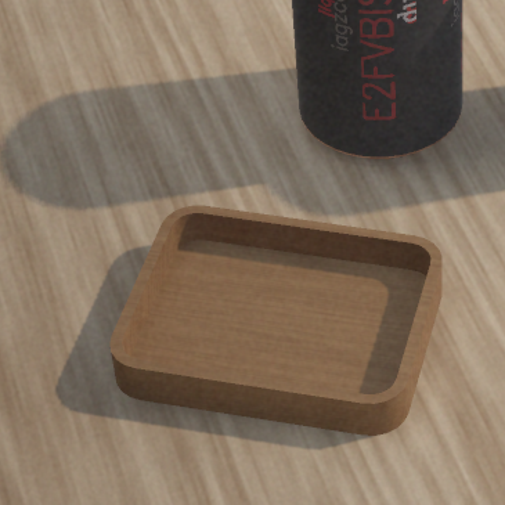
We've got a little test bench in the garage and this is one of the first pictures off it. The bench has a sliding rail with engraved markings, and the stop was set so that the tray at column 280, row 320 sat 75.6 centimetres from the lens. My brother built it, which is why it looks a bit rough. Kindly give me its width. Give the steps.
Depth ≈ 75.6 cm, as given
Opposite edges: (130, 294), (428, 341)
Size in the image = √((428 − 130)² + (341 − 294)²) = 302 px
Focal length ≈ 1980 px
True size = depth × size in the image / focal length = 75.6 × 302 / 1980 = 11.5 cm
